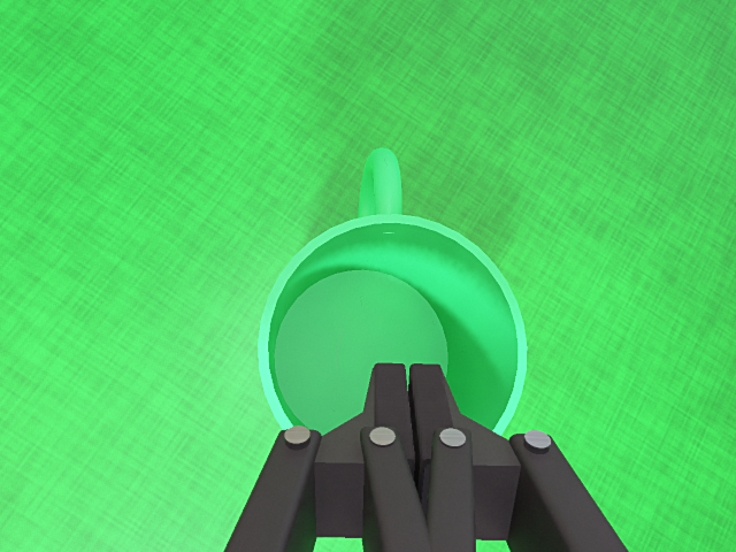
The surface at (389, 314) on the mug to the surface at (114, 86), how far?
It comes to 17 cm.
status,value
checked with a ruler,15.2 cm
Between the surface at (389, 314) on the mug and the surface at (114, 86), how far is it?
It's 15.2 cm, as stated.
